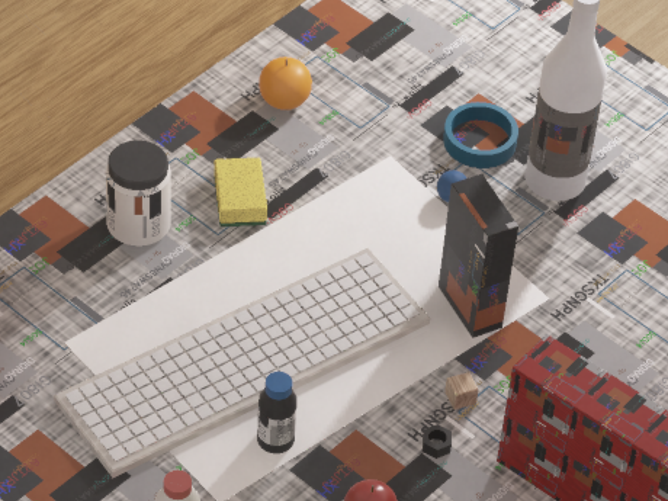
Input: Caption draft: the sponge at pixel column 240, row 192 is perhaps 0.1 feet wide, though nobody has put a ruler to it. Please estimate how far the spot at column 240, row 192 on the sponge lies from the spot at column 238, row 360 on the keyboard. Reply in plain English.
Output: Just about 0.8 feet.
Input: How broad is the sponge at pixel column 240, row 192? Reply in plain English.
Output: Around 0.2 feet across.
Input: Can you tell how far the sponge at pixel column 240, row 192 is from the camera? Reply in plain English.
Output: 10.2 feet or so.
